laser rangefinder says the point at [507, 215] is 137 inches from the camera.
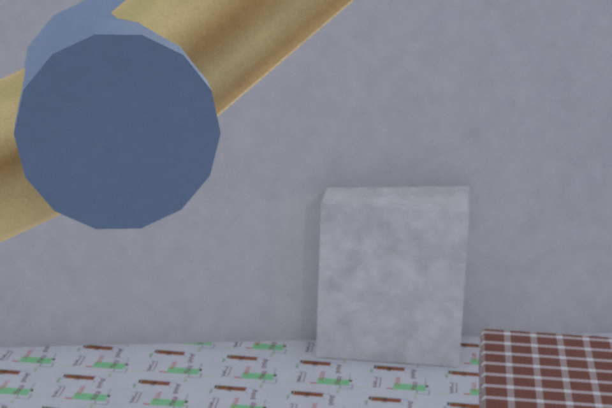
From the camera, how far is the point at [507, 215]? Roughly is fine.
137 inches
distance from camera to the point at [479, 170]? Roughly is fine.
About 135 inches
